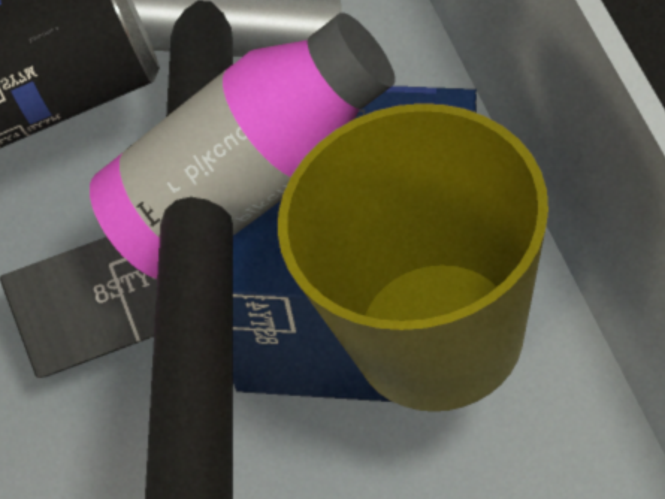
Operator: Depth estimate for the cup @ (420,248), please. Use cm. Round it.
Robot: 59
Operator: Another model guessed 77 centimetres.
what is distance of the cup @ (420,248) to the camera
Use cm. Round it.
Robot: 59
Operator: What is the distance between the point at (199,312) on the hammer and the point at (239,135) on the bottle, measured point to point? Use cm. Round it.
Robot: 7
